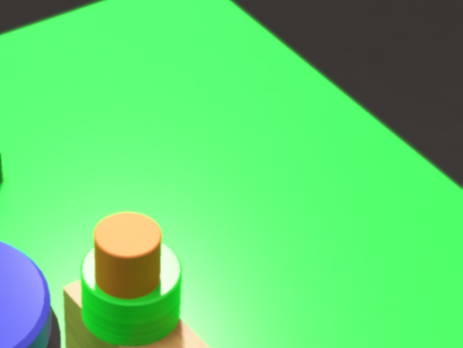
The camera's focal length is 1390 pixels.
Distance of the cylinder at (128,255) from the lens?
about 21.7 inches
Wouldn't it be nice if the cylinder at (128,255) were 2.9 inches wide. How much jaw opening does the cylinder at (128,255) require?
about 1 inch
